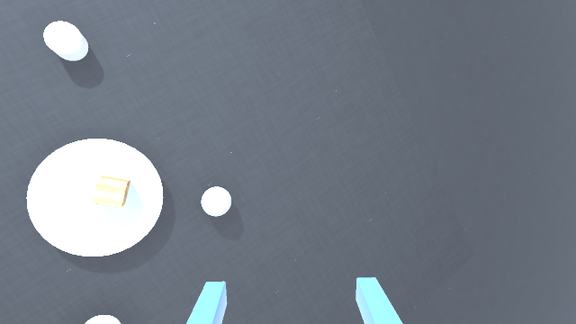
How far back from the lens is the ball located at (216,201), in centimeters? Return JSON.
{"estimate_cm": 42.9}
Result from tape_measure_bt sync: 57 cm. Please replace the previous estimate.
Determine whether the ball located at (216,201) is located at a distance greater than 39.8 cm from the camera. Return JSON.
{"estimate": true}
